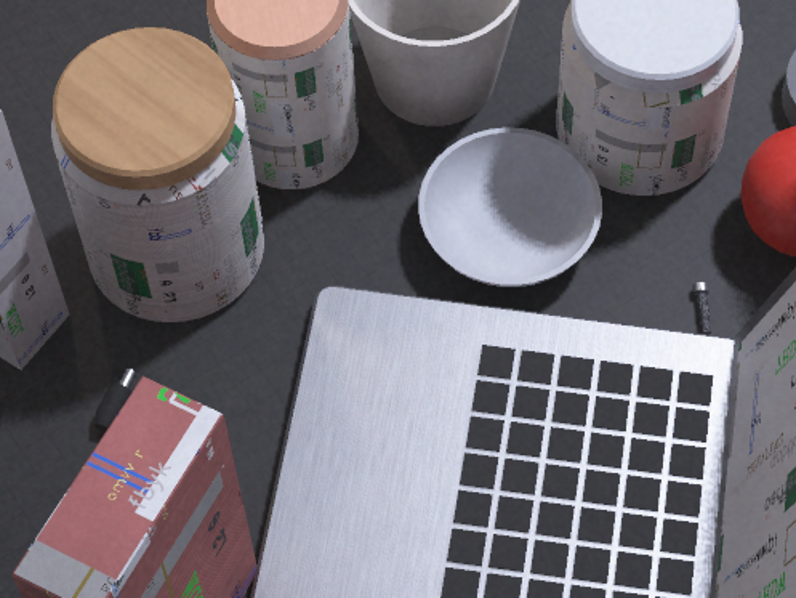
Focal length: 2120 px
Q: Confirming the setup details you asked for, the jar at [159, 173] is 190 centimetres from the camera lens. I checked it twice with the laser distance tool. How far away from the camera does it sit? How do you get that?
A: Distance from the camera = 190.0 cm (given)
No estimate is needed, so the answer is 190.0 cm.
